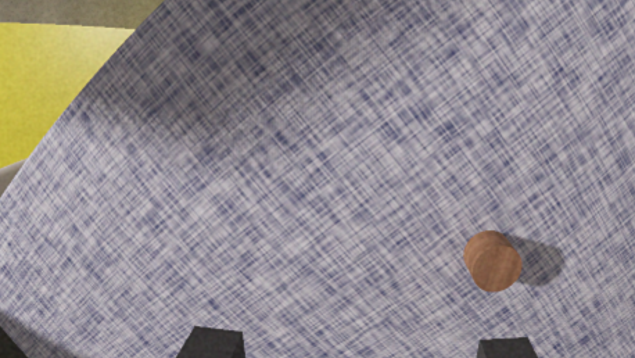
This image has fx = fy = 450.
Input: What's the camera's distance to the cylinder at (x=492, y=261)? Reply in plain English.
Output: Close to 21.5 centimeters.
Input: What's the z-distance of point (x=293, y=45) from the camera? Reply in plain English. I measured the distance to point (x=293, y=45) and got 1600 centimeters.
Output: Roughly 21.5 centimeters. The 1600 centimeters figure must have the wrong number or unit.
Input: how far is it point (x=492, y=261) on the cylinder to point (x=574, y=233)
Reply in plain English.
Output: roughly 6.2 centimeters
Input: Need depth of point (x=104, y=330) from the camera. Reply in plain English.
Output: It's about 27.5 centimeters away.
